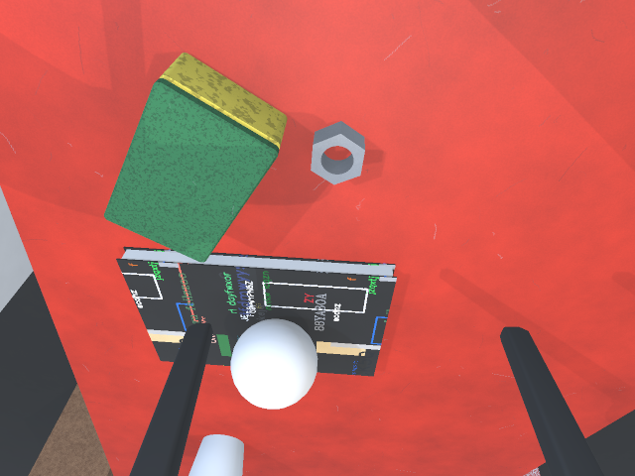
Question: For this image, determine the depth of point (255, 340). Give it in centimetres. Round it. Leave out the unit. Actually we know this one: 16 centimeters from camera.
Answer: 16

